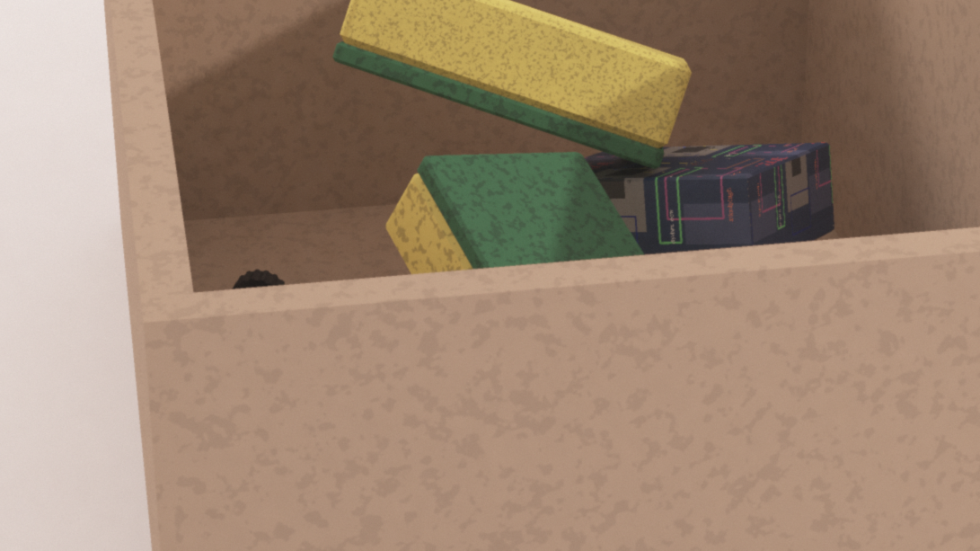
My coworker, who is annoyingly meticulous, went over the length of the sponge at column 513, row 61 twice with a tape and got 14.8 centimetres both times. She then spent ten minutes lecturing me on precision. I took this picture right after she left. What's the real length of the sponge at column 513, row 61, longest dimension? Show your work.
Actual span ≈ 14.8 cm (from the question)
There's nothing to calculate: the length is 14.8 cm.
